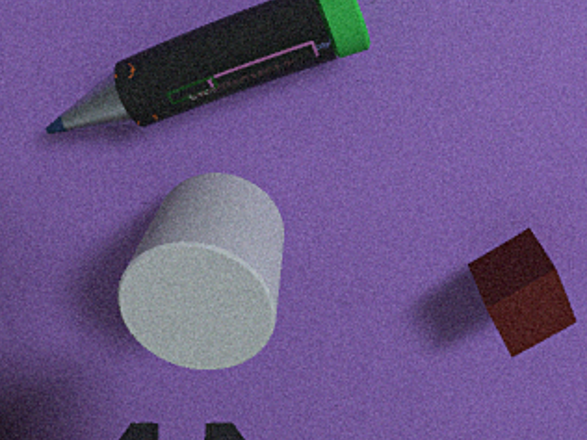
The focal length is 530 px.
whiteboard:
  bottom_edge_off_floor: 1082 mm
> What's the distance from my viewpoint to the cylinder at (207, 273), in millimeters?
117
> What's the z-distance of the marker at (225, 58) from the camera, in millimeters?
115
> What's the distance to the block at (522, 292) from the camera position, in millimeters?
138
